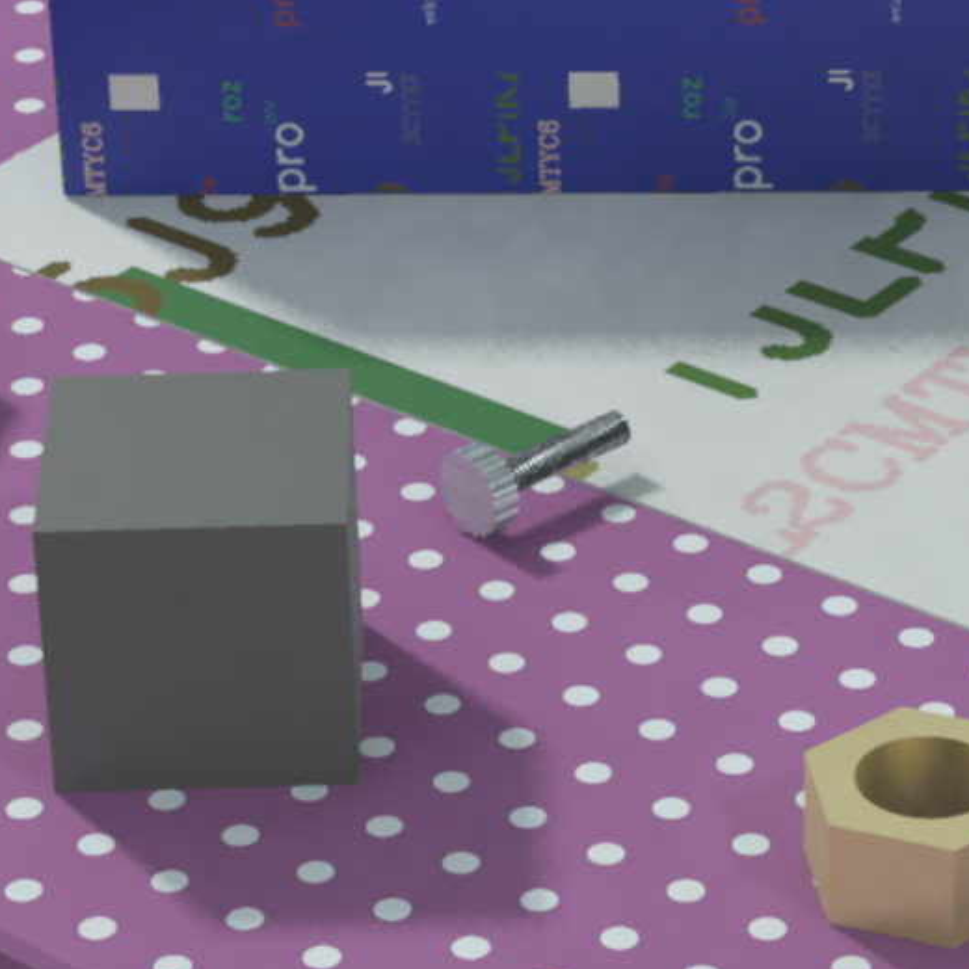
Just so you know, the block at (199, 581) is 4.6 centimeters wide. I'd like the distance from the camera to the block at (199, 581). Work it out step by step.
Actual span ≈ 4.6 cm (your figure)
Opposite edges: (37, 585), (359, 576)
Span in the image = √((359 − 37)² + (585 − 576)²) = 322 px
Focal length ≈ 5290 px
Distance = focal length × actual span ÷ span in the image = 5290 × 4.6 ÷ 322 = 75.6 cm
